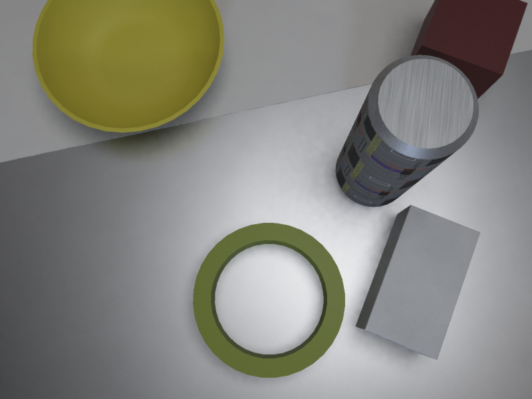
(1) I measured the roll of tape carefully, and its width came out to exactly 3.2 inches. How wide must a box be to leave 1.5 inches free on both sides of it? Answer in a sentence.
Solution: That would be 6.2 inches.
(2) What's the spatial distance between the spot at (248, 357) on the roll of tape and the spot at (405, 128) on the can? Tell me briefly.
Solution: Straight line: 5.7 inches.
